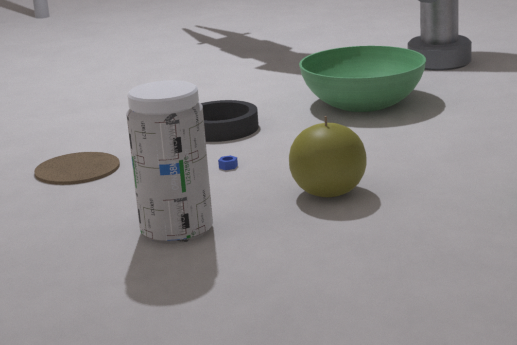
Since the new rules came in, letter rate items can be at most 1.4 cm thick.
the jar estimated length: 15.4 cm
